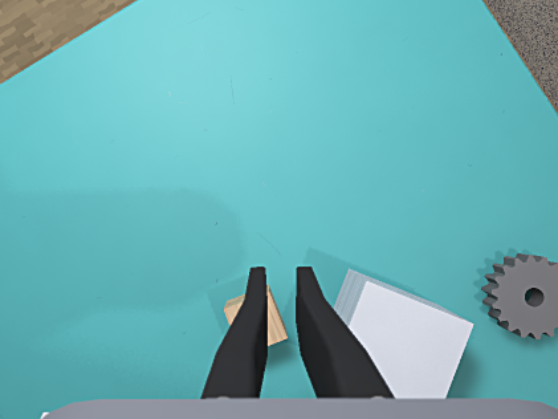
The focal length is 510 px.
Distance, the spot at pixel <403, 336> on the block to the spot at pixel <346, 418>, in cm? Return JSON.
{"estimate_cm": 15.6}

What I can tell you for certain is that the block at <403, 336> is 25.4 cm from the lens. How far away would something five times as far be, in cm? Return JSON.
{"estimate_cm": 127}

